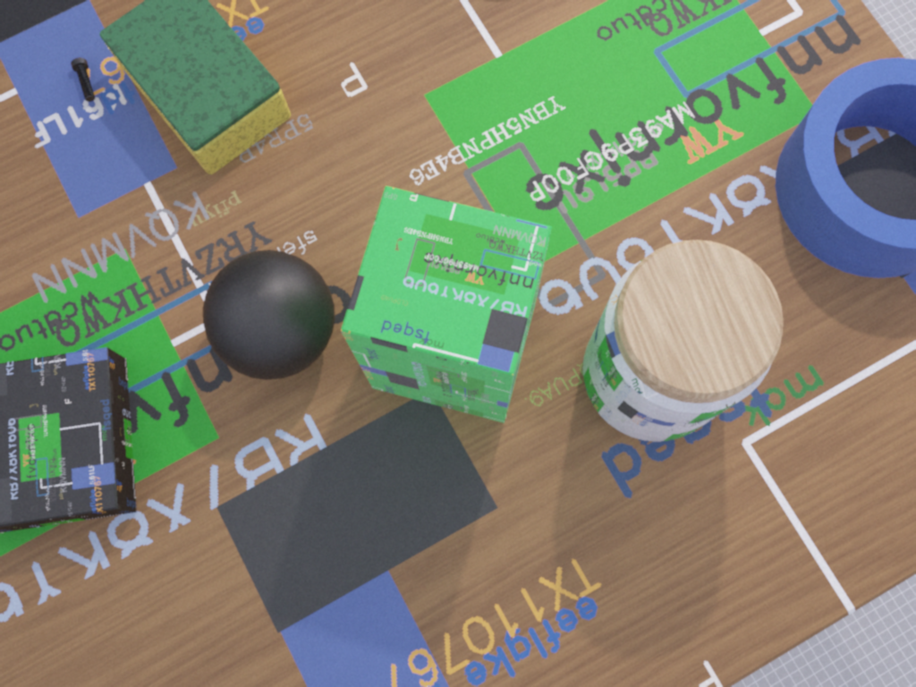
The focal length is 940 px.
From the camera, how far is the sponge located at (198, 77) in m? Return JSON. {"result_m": 0.513}
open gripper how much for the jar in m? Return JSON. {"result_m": 0.074}
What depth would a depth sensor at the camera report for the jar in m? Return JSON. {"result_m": 0.393}
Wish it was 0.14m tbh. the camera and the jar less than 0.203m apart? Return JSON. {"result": false}
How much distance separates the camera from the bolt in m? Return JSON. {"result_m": 0.548}
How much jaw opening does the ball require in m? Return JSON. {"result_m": 0.064}
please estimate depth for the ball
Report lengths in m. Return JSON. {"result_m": 0.452}
